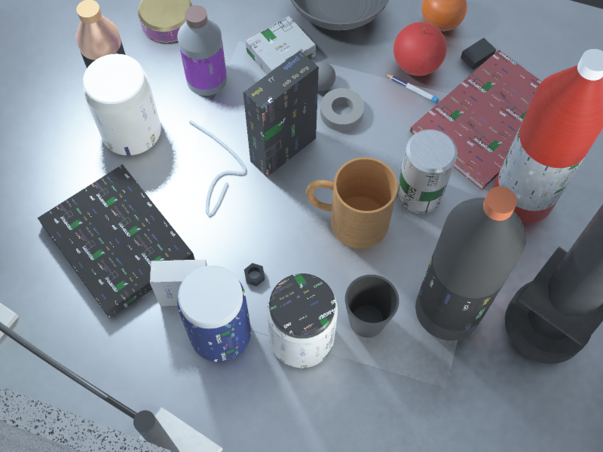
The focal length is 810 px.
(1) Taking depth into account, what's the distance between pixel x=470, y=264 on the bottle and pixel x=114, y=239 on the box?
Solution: ~0.494 metres.
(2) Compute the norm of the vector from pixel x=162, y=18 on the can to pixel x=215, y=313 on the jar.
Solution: ~0.541 metres.
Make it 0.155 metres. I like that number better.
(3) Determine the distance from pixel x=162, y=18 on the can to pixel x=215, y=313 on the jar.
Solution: ~0.541 metres.
